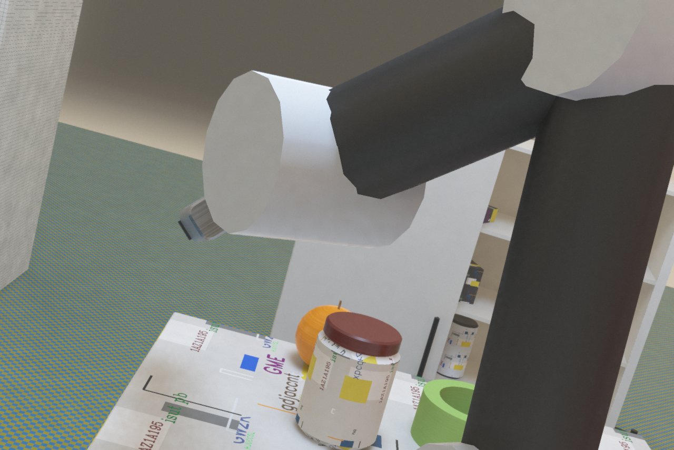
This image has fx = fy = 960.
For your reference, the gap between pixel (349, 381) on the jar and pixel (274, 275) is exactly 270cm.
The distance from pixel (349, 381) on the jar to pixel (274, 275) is 270cm.
